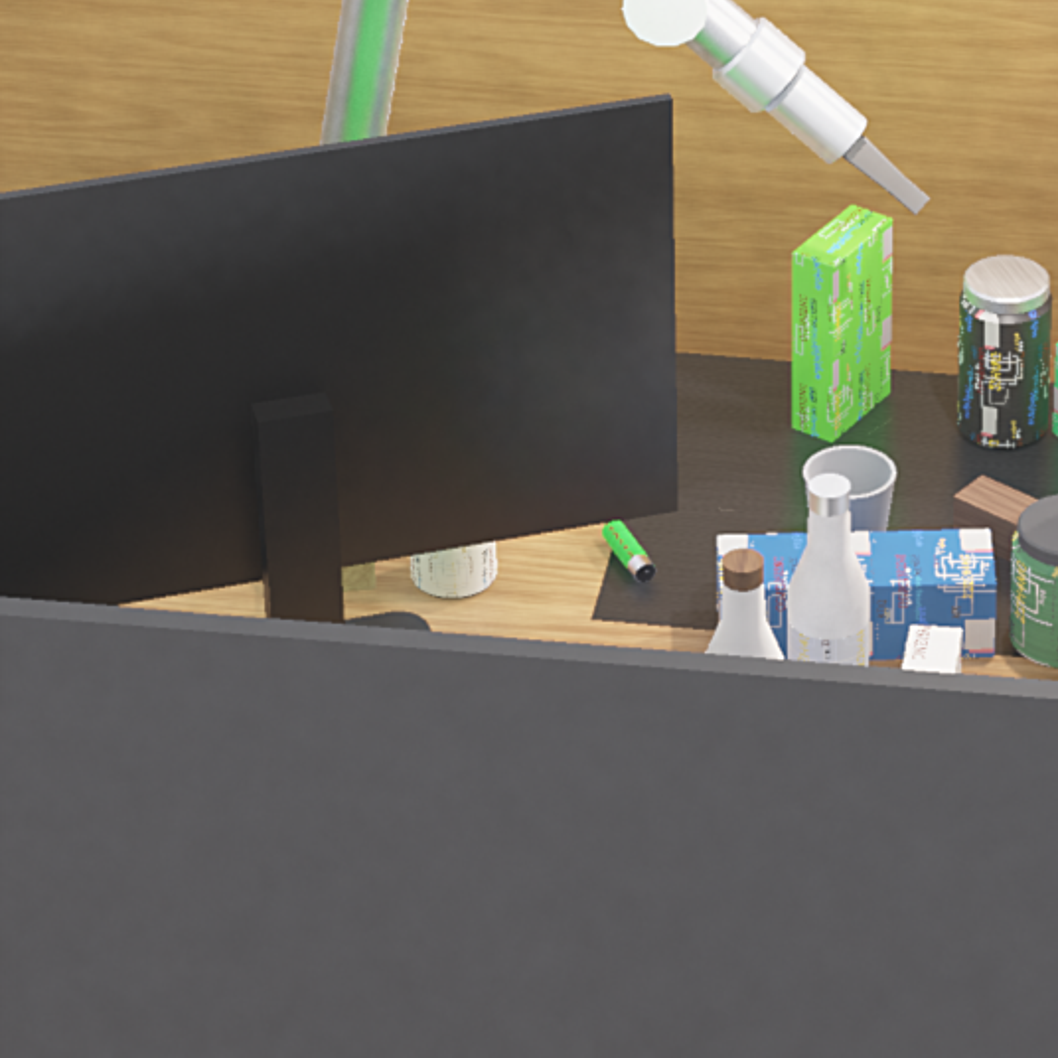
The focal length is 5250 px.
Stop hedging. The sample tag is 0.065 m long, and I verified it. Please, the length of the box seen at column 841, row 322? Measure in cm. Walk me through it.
Depth ~ 423.1 cm
Edge pixels: (841, 214), (841, 433)
Size in the image = 433 - 214 = 219 px
Actual size = depth * size in the image / focal length = 423.1 * 219 / 5250 = 17.6 cm
